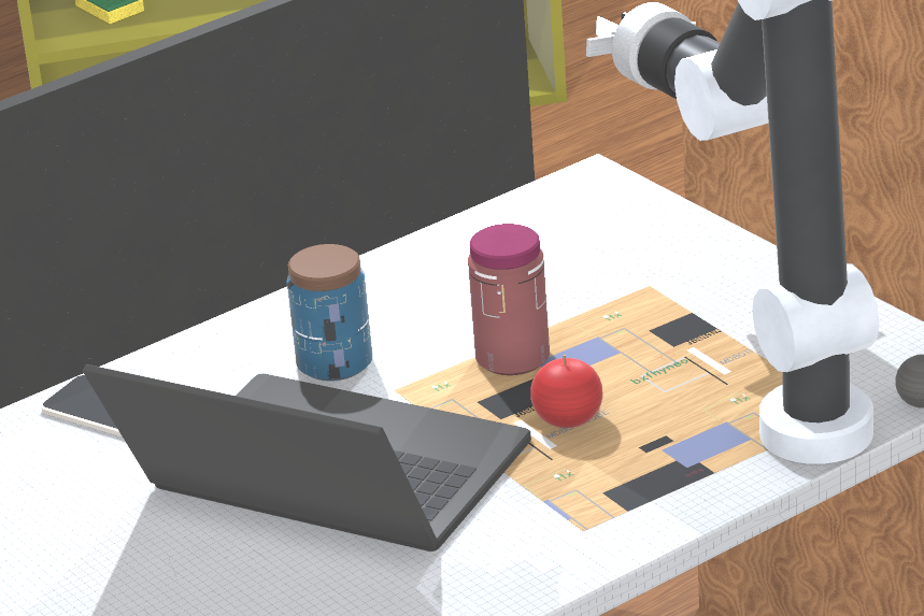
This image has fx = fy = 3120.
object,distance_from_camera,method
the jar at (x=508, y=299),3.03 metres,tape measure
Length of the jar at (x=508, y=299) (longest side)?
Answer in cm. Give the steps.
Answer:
Depth: about 303.0 cm (from the question)
Edge pixels: (503, 223), (513, 374)
Size in the image = sqrt((513 - 503)^2 + (374 - 223)^2) = 151 px
Actual size = depth * size in the image / focal length = 303.0 * 151 / 3120 = 14.7 cm
